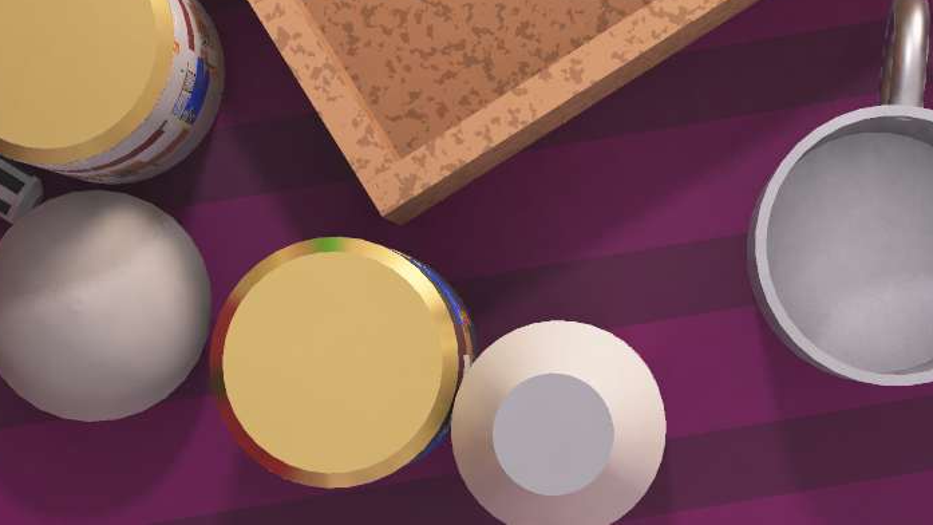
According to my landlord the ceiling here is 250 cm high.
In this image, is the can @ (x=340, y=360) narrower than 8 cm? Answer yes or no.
yes

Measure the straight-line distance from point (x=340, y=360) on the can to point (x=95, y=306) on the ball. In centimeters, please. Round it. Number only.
9

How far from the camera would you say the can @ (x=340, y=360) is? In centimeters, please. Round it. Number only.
91

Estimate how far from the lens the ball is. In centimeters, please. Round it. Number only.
96

